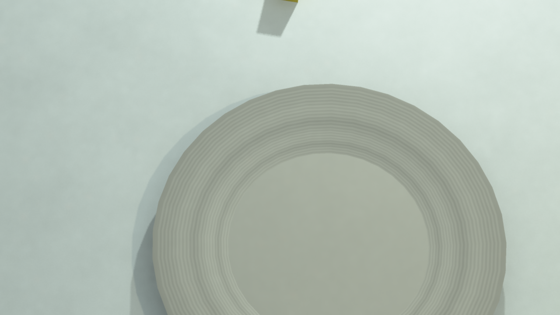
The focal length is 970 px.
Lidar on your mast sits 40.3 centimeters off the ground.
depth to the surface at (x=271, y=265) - 72.1 centimeters
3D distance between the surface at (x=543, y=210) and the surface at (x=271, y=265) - 21.4 centimeters
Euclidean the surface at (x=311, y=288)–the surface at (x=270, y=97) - 15.8 centimeters
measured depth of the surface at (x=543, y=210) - 74.3 centimeters
